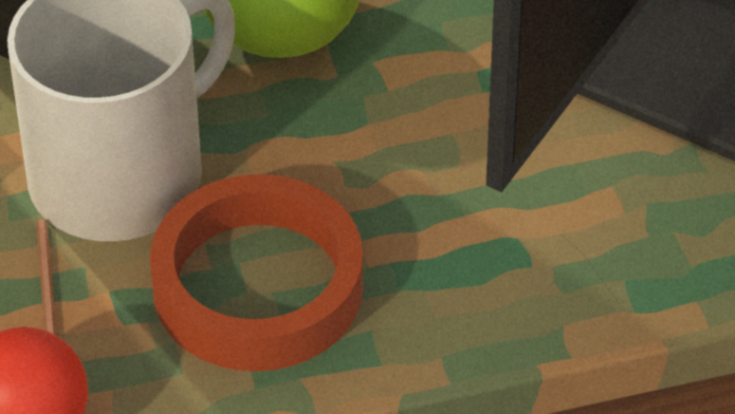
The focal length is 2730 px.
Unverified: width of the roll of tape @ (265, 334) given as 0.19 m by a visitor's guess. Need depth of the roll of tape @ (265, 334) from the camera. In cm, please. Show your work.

Real size ≈ 9.7 cm
Edges: (151, 272), (362, 272)
Apparent size = 362 - 151 = 211 px
Depth = focal length * real size / apparent size = 2730 * 9.7 / 211 = 125.5 cm
